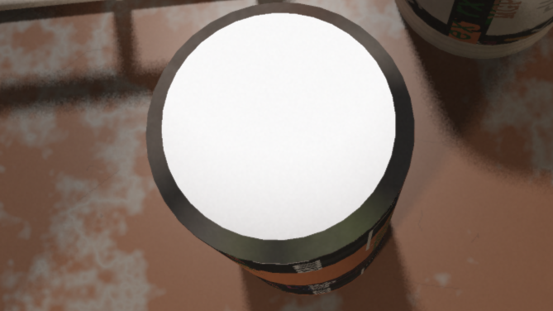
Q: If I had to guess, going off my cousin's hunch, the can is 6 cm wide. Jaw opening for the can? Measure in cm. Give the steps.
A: Depth ≈ 16.6 cm
Opposite edges: (170, 61), (394, 207)
Size in the image = √((394 − 170)² + (207 − 61)²) = 267 px
Focal length ≈ 850 px
Physical size = depth × size in the image / focal length = 16.6 × 267 / 850 = 5.2 cm
